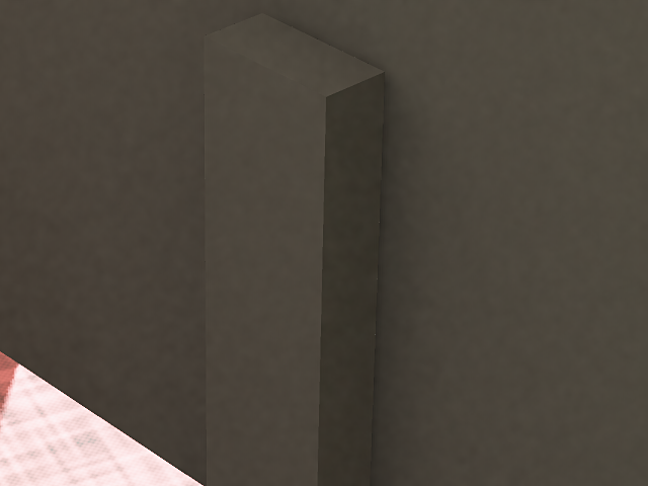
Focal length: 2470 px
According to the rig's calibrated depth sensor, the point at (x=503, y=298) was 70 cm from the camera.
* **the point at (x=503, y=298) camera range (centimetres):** 70
